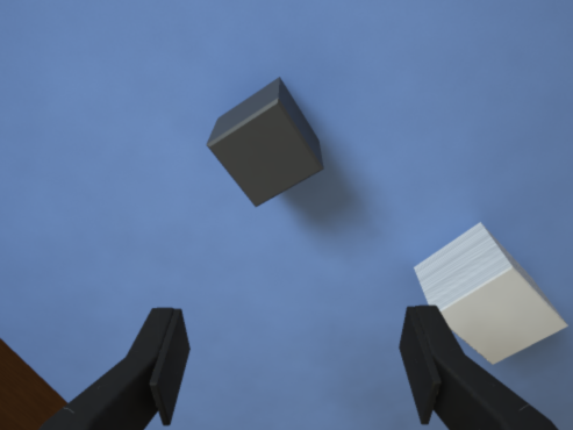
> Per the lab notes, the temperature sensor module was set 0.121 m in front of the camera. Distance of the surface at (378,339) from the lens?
0.279 m
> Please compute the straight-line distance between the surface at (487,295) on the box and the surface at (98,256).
0.219 m
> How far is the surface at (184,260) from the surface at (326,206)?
0.092 m
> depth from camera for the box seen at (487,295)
0.202 m
